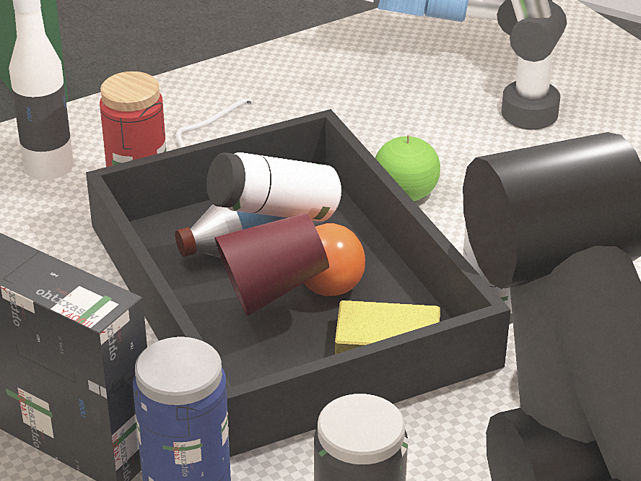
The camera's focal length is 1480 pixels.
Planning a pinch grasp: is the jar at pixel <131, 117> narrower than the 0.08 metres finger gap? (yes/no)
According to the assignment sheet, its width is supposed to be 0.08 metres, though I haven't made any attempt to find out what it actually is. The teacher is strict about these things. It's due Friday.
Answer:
Yes
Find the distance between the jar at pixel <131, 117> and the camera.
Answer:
1.62 metres
